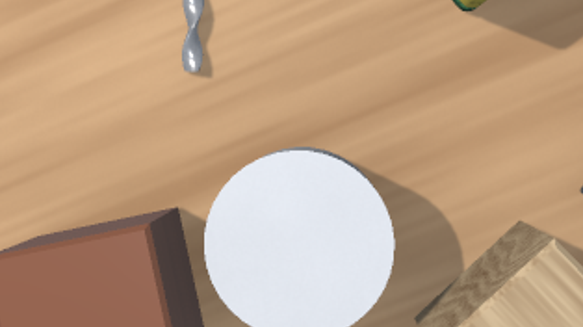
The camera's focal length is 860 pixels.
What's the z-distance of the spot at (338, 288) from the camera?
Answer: The camera is 19 cm from the spot at (338, 288).
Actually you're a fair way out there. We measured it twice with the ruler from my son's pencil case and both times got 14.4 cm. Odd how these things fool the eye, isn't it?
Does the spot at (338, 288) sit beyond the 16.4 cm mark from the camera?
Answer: nope
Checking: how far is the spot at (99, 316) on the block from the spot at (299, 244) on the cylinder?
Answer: It comes to 3.5 cm.
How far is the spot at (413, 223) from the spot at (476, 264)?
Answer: It comes to 1.4 cm.
